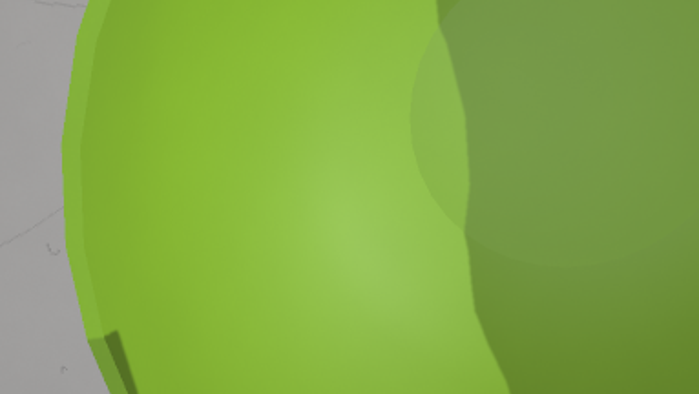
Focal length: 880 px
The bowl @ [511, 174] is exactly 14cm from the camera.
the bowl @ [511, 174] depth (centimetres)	14
